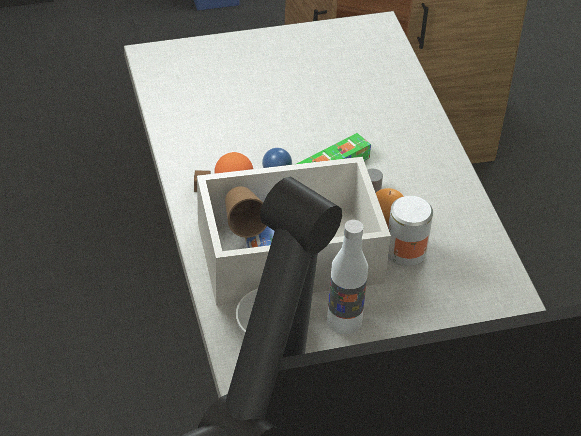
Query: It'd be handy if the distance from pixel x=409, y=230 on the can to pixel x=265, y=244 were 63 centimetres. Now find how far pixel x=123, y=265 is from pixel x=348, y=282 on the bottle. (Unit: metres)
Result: approx. 1.51 metres
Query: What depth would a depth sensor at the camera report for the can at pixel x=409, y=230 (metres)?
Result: approx. 2.35 metres
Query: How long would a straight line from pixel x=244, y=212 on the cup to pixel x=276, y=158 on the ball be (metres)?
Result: approx. 0.17 metres
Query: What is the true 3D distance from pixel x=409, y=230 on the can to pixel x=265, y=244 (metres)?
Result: approx. 0.25 metres
